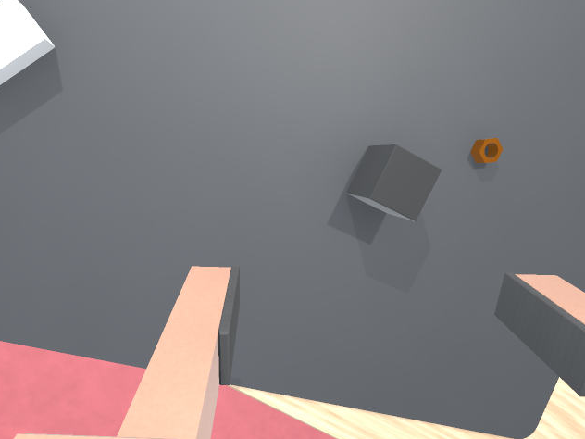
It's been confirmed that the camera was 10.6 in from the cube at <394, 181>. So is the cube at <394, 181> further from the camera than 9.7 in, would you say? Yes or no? Yes.
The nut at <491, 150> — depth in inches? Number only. 13
